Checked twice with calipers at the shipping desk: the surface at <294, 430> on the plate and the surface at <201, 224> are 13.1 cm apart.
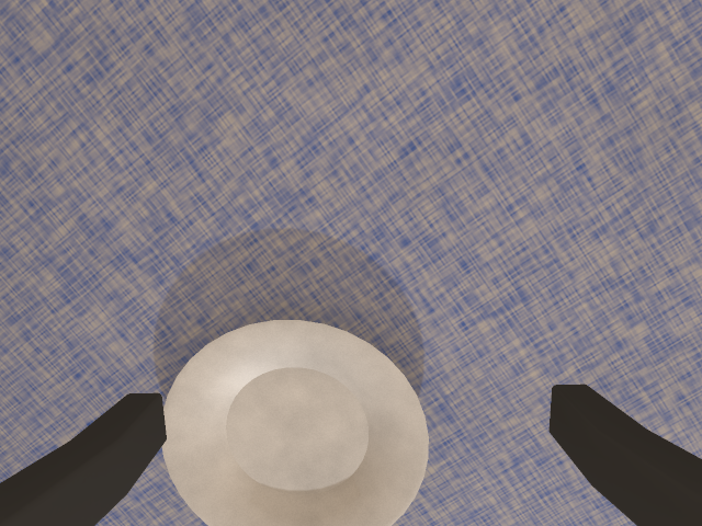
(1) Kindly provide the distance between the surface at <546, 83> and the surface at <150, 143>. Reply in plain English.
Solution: 20.4 cm
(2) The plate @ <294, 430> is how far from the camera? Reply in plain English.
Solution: Depth: 25.5 cm.
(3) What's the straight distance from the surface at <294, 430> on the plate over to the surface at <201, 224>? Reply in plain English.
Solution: I get 13.1 cm.
